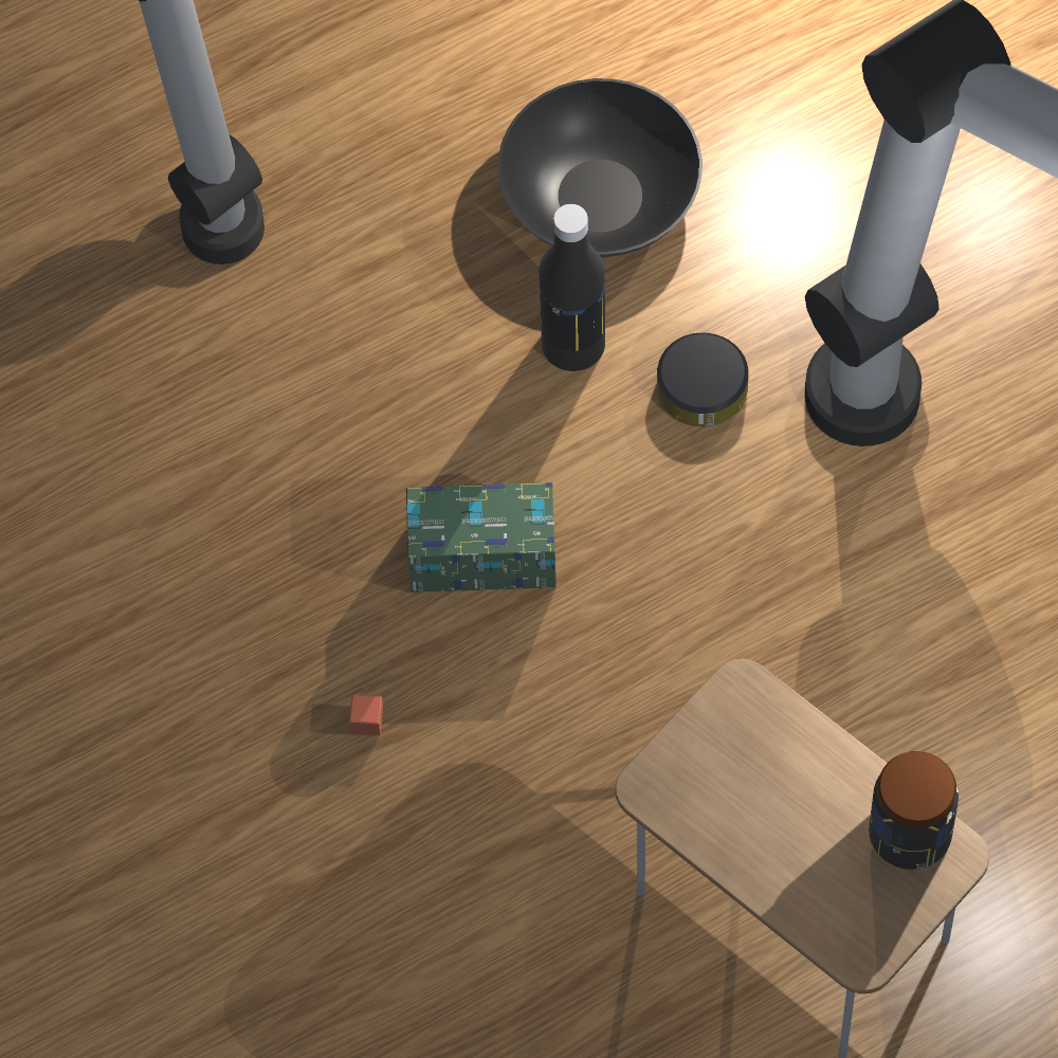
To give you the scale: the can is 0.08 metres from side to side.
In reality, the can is 0.08 metres wide.
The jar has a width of 0.07 metres.
